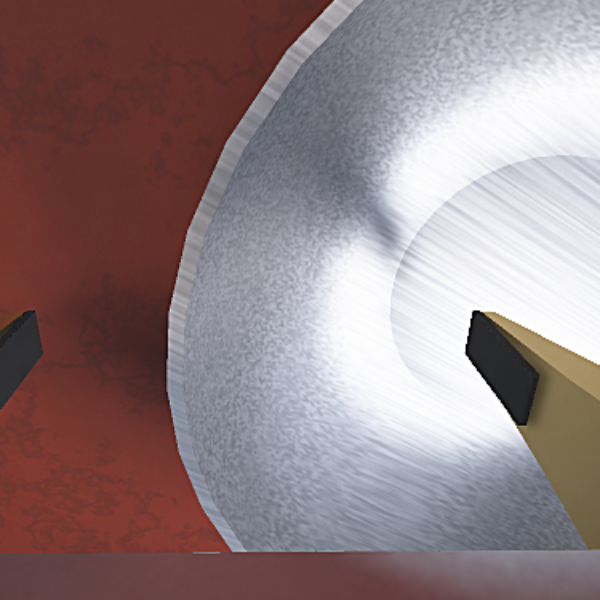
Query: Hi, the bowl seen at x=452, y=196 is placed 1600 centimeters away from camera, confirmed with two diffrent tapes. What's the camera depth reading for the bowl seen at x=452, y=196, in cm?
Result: I think there's been a mix-up: it looks like 13.1 centimeters, not 1600 centimeters.
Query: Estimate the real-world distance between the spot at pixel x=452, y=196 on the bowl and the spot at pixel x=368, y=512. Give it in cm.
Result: approx. 9.5 centimeters
